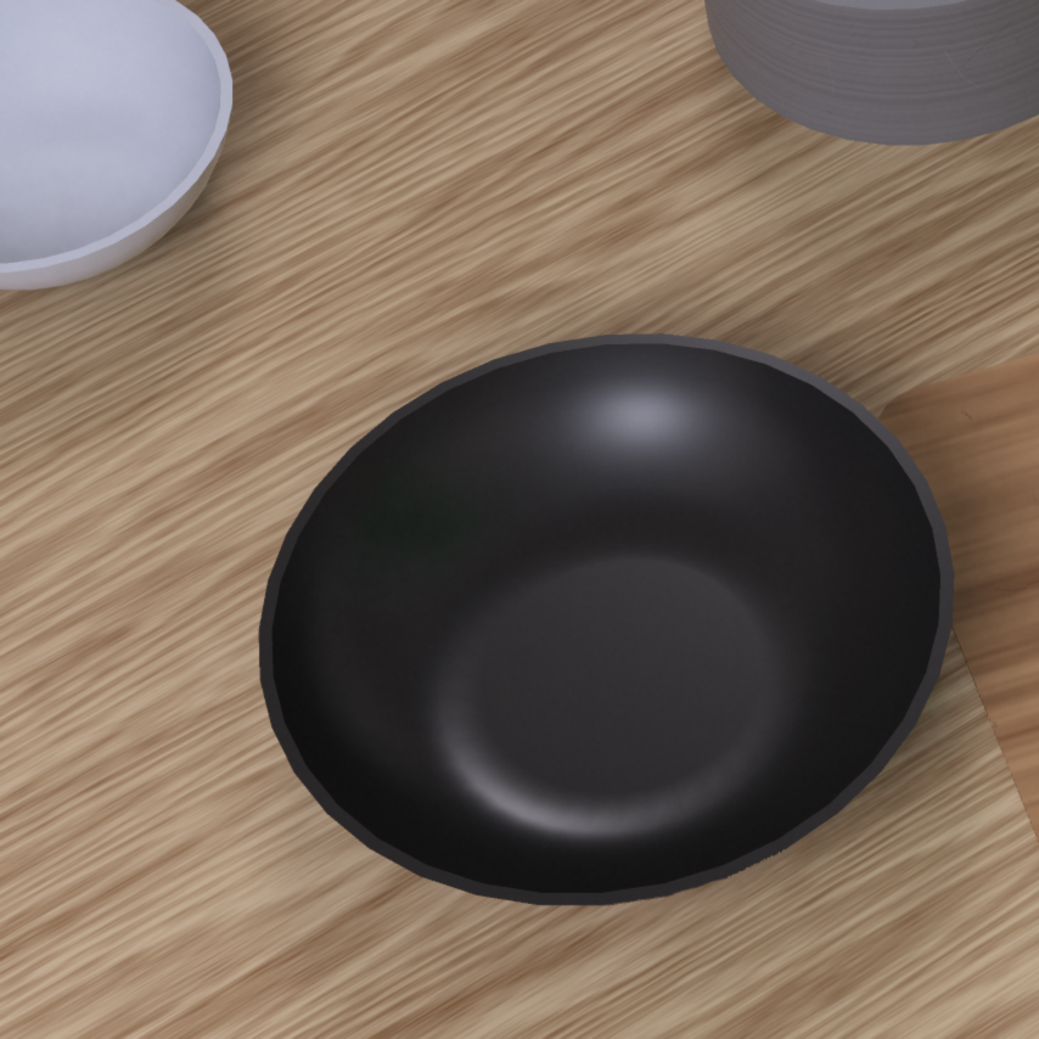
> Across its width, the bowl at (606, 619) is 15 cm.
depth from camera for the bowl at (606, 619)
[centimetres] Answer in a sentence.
The depth at the bowl at (606, 619) is 78 cm.
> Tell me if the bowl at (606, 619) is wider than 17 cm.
No.
